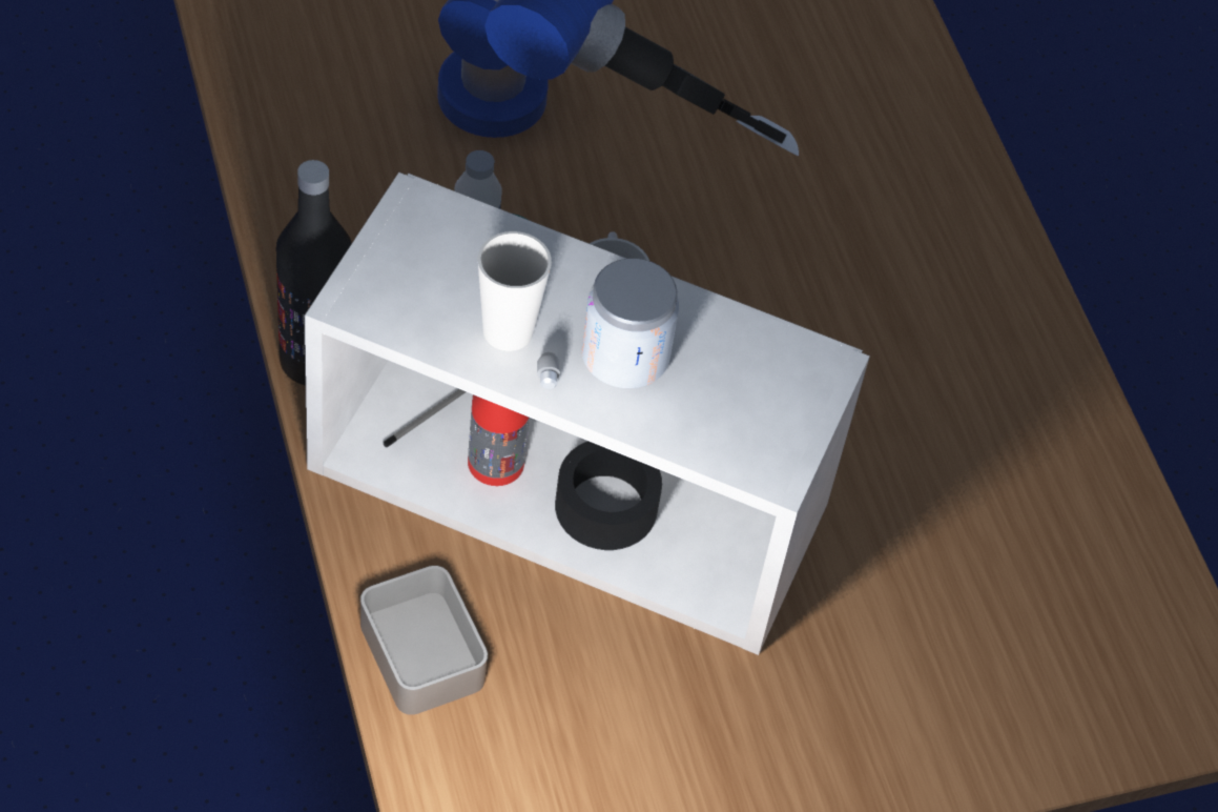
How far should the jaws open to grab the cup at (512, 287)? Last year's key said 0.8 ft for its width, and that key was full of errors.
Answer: approx. 0.2 ft
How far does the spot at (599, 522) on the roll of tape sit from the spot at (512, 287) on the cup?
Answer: approx. 1.1 ft
